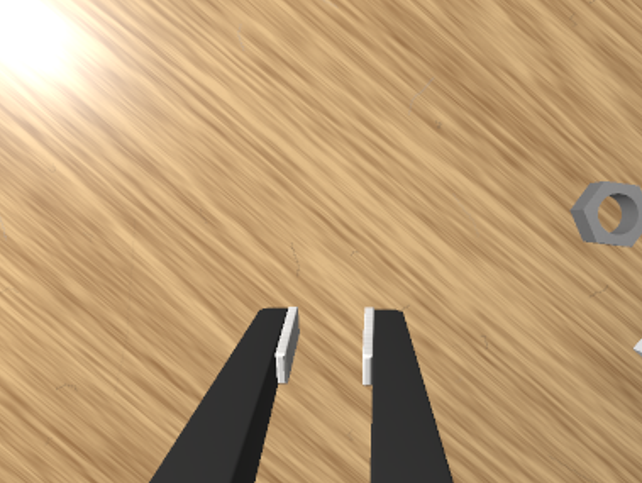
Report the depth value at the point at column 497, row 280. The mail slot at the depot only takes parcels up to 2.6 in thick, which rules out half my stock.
approx. 6.9 in
